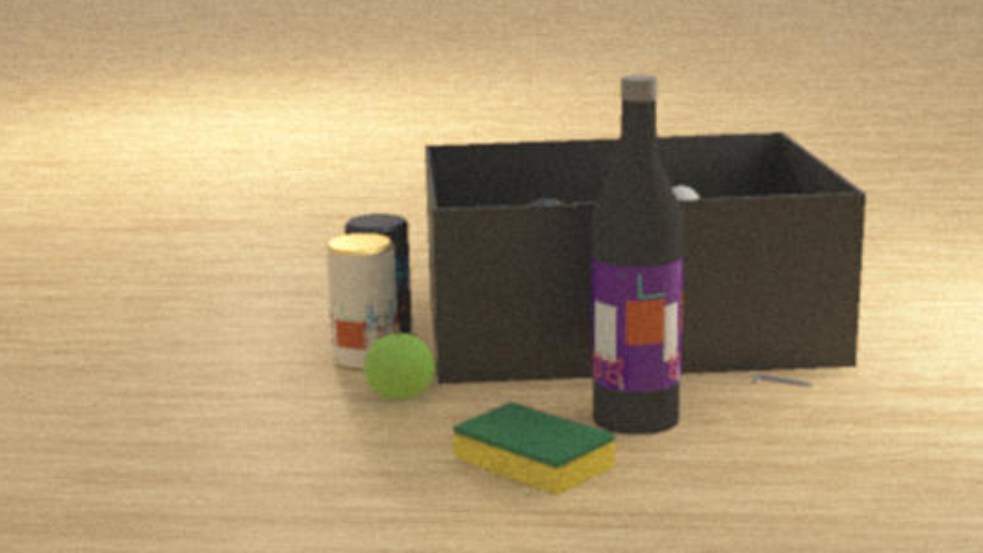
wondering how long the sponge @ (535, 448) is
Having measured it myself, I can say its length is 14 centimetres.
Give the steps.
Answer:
Real size ~ 14.0 cm, as given
Answer: 14.0 cm
